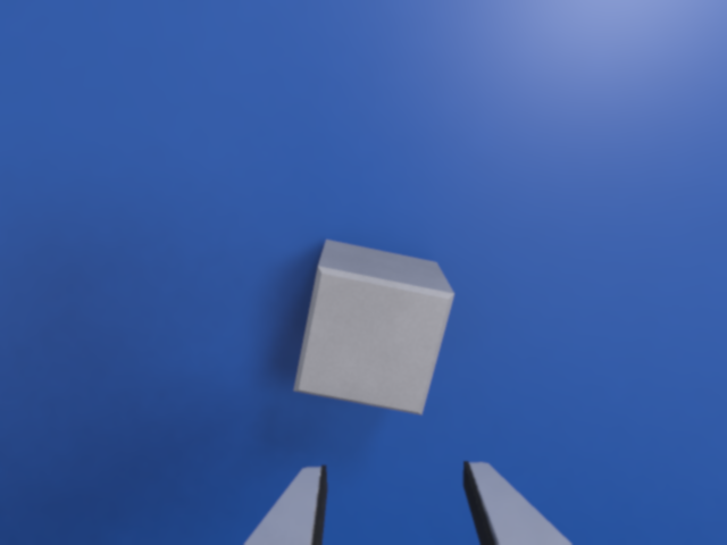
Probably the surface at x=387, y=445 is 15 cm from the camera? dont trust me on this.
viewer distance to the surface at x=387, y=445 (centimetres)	18.5
